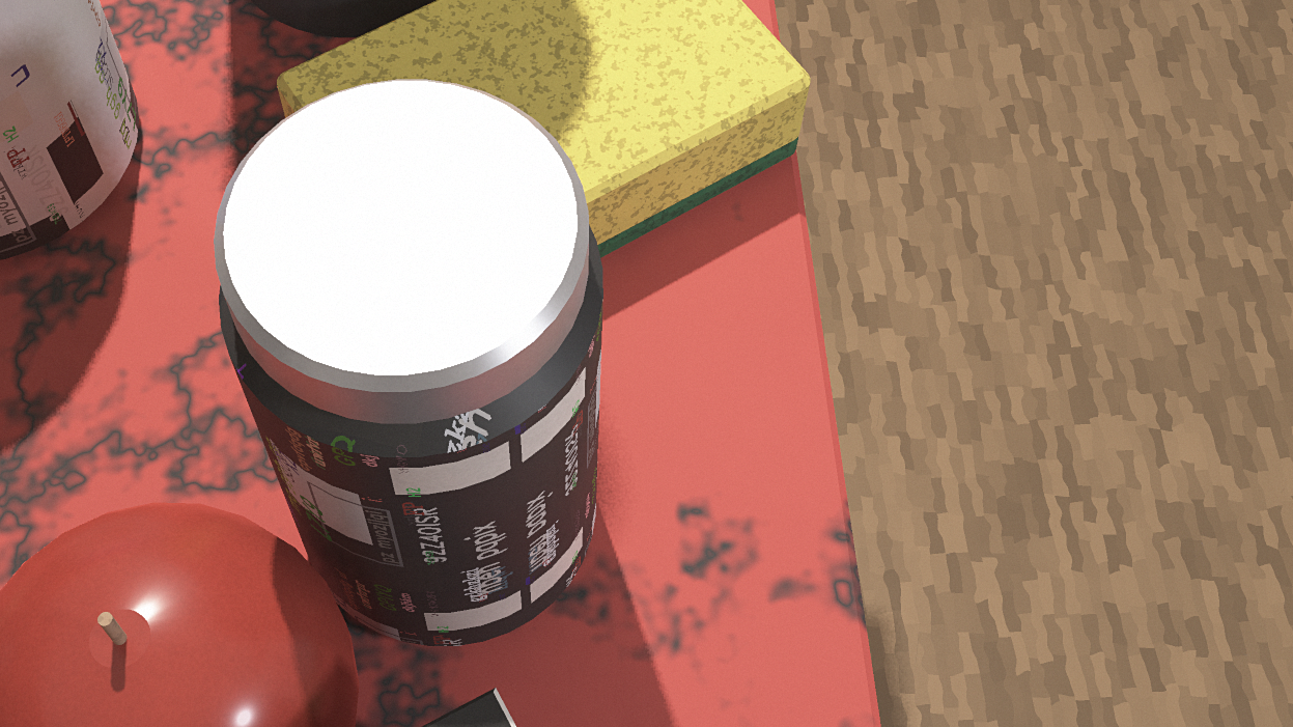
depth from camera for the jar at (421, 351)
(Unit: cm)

24.4

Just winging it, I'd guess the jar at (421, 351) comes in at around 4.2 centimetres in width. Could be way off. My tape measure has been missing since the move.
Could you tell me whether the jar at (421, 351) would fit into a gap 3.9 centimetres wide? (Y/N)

N.

